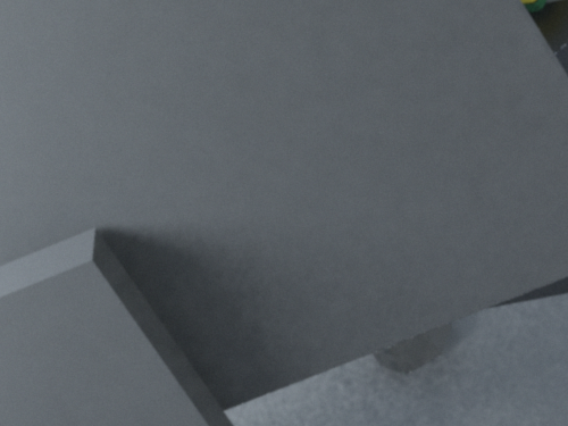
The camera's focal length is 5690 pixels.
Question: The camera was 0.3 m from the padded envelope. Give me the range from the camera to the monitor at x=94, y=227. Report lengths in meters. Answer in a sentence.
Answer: The distance from the camera to the monitor at x=94, y=227 is 2.7 m.

